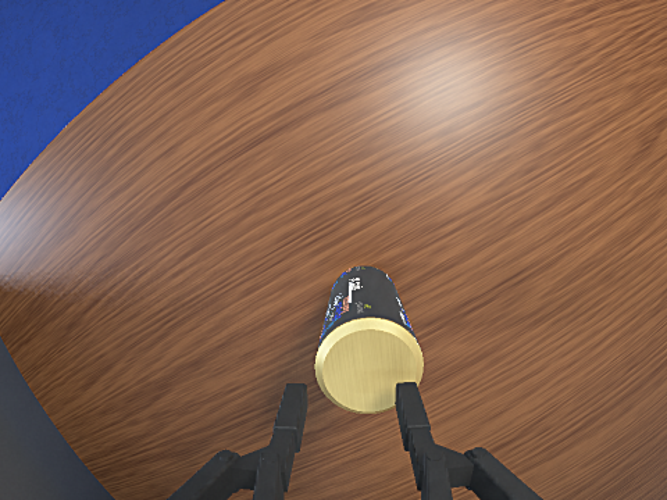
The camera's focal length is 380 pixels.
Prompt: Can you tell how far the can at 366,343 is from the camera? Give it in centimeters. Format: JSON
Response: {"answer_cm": 17.1}

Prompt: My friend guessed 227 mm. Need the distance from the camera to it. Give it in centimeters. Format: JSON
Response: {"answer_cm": 17.1}

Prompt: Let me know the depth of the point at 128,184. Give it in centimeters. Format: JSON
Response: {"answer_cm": 30.3}

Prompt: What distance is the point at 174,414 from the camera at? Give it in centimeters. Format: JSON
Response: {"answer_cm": 33.6}

